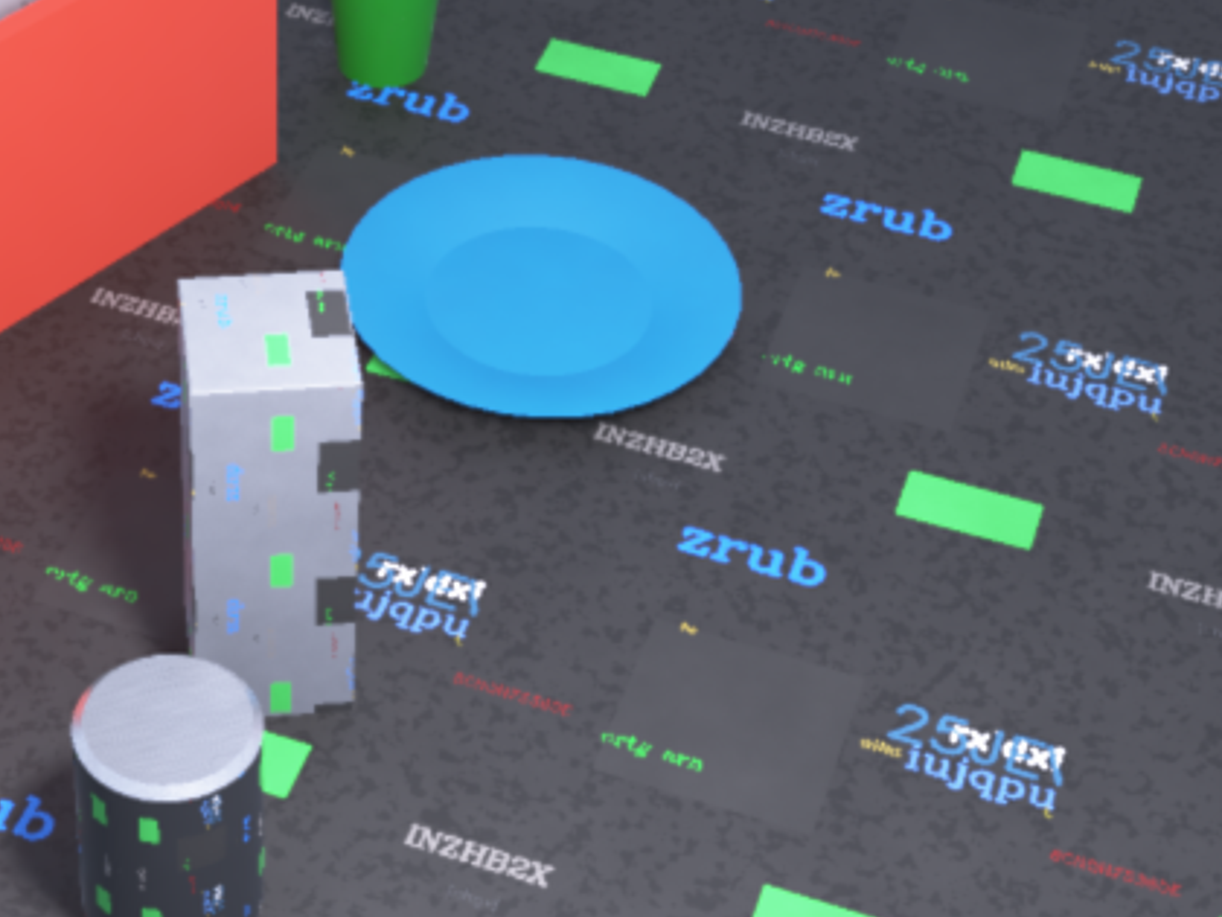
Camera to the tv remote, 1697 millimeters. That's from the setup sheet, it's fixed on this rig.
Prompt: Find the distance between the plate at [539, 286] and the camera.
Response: The camera is 1550 millimeters from the plate at [539, 286].

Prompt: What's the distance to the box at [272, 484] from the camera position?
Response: The depth is 1246 millimeters.

